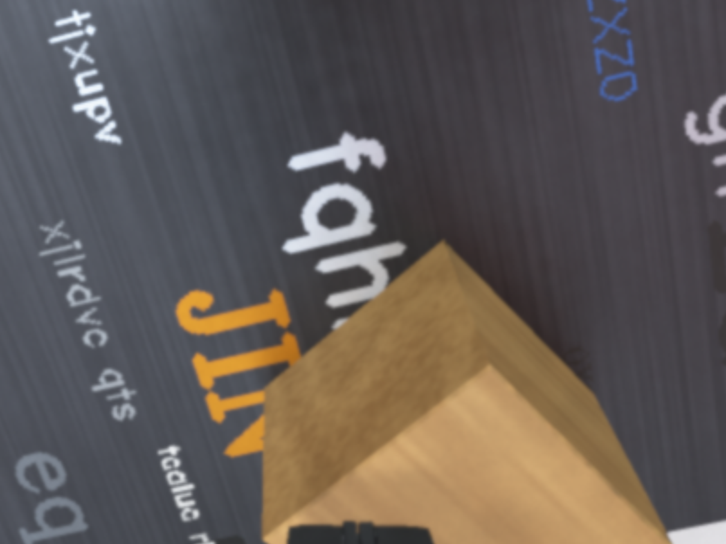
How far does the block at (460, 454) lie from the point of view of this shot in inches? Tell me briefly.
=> Roughly 5.3 inches from the viewpoint.
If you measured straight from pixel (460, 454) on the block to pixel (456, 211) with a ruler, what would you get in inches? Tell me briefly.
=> Approximately 1.7 inches.
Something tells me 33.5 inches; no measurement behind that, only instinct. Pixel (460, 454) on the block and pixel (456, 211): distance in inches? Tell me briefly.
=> Roughly 1.7 inches.
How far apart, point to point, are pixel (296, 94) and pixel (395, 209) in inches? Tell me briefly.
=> 0.9 inches or so.
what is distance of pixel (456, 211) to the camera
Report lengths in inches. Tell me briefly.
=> Somewhere near 6.3 inches.
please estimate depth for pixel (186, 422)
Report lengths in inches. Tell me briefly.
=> The camera is 6.8 inches from pixel (186, 422).
